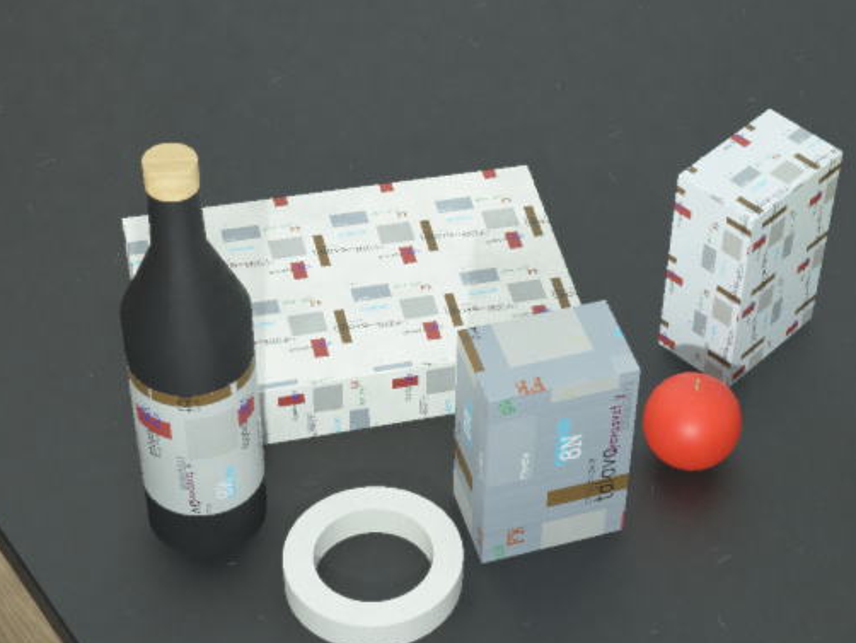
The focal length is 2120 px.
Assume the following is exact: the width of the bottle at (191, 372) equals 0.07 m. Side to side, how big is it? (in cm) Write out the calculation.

Actual size ~ 7.0 cm (given)
So the width is 7.0 cm.
